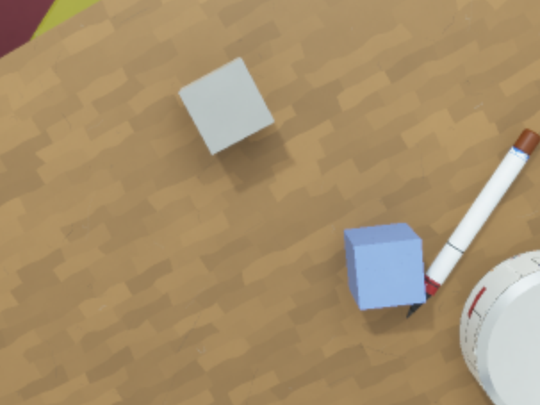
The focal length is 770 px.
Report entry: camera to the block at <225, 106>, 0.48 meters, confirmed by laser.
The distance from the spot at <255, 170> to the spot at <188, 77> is 0.08 meters.
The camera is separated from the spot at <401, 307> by 0.564 meters.
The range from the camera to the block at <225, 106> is 0.48 meters.
